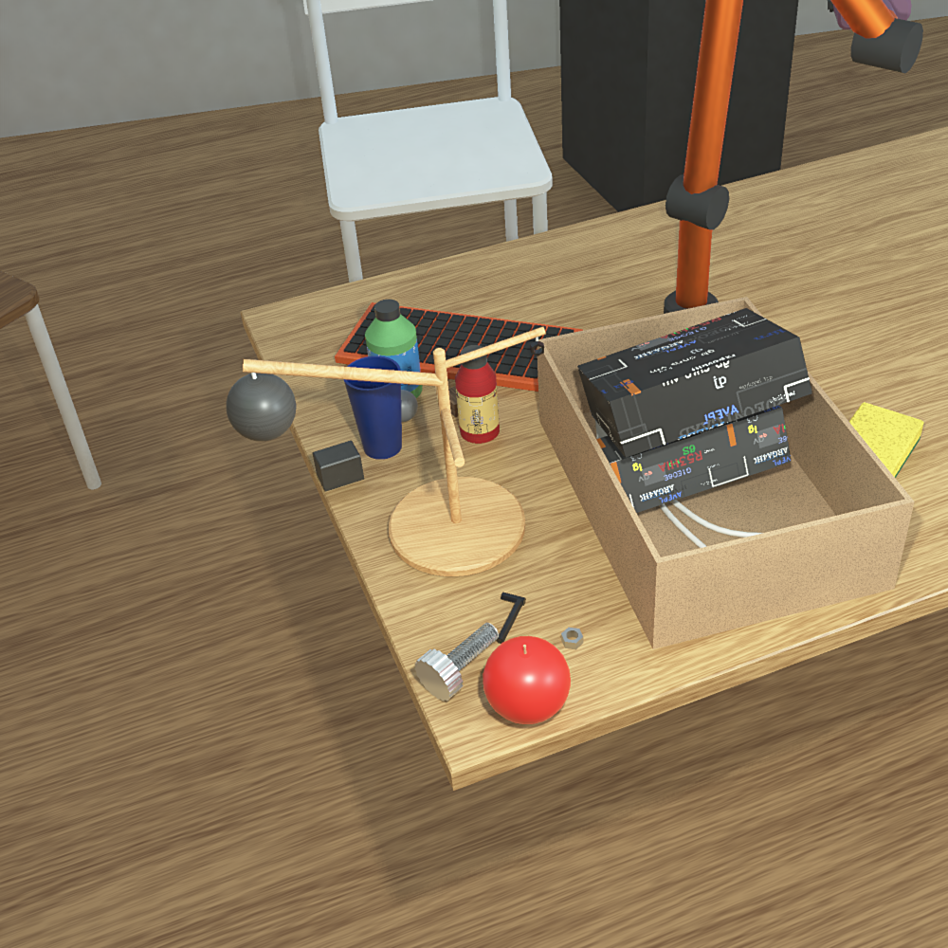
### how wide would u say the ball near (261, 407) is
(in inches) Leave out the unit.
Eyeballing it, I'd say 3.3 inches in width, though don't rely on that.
2.6

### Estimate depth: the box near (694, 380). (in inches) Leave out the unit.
46.8

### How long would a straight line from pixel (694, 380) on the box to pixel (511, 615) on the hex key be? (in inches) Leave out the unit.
11.7

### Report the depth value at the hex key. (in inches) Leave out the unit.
48.5

